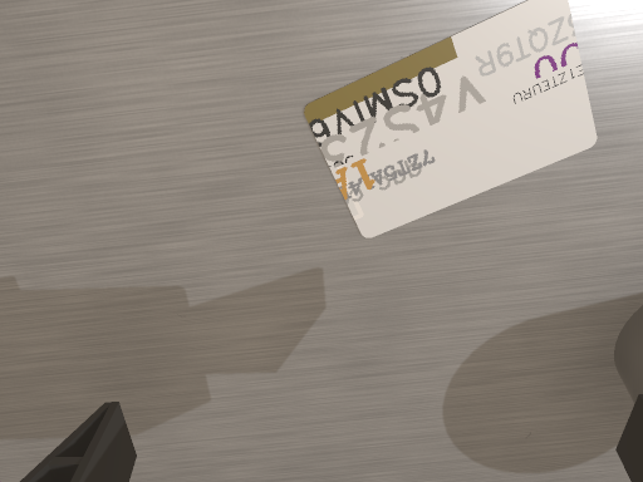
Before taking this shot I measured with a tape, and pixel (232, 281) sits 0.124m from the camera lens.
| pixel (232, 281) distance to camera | 0.124m |
